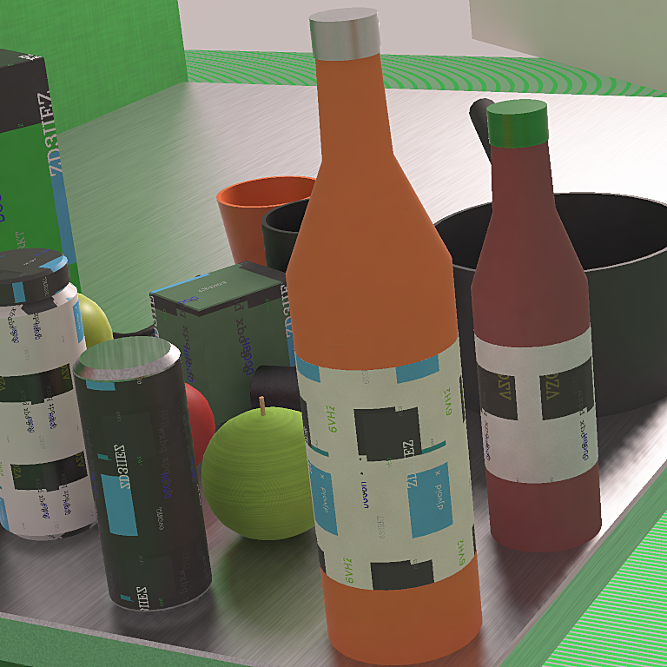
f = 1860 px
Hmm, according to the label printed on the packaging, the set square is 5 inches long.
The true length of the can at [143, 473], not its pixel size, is 6 inches.
